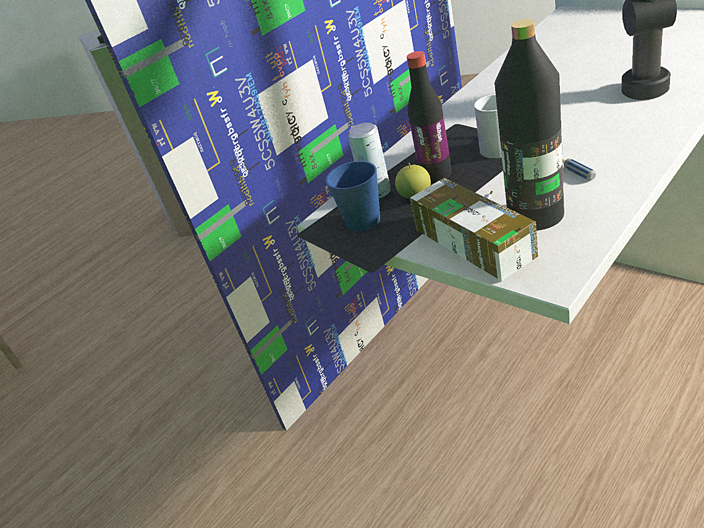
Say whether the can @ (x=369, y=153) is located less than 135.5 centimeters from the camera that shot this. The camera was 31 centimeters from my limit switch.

Yes

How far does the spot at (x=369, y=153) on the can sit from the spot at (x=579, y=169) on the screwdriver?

35.4 centimeters

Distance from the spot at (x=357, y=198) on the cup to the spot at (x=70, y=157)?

332.1 centimeters

